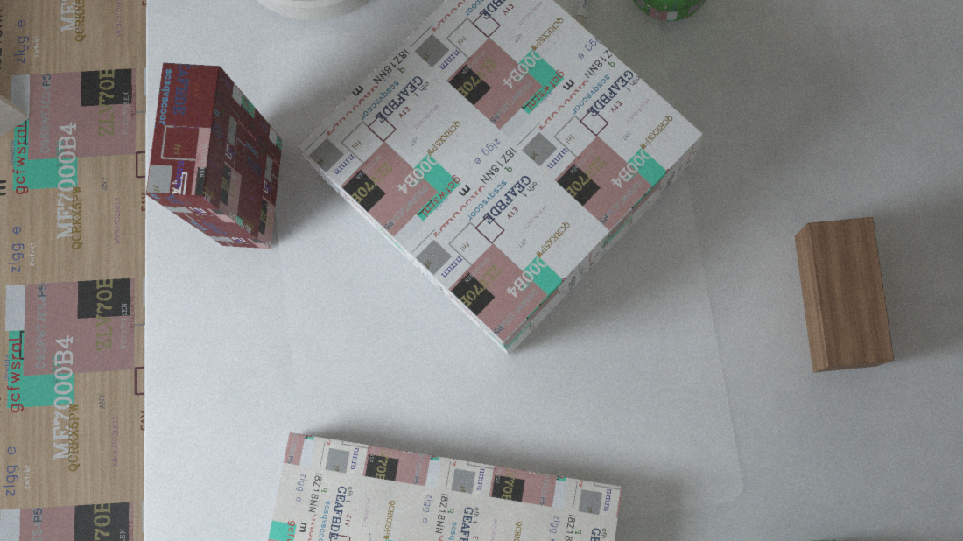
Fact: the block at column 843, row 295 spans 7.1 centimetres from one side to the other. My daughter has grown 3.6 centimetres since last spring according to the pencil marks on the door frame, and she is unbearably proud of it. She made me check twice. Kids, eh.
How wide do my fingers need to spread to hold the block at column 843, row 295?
7.1 centimetres.
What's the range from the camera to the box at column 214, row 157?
~95.8 centimetres.
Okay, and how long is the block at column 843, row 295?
~12.8 centimetres.
